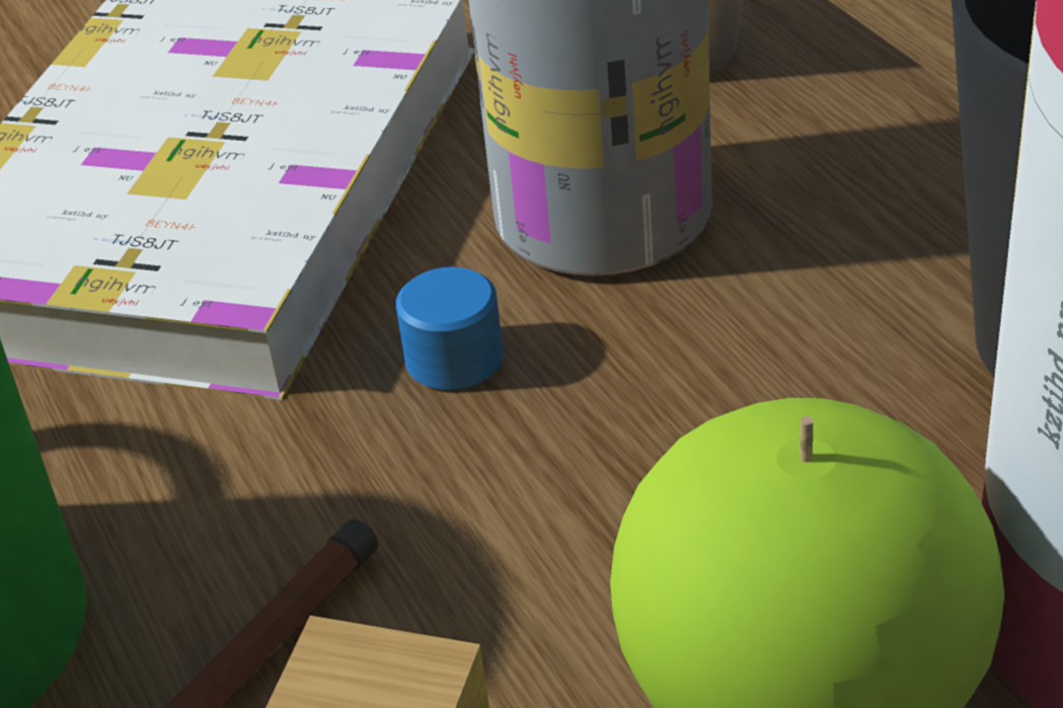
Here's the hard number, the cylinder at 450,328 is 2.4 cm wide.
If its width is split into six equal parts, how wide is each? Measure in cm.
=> 0.4
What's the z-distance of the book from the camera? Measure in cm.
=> 49.7
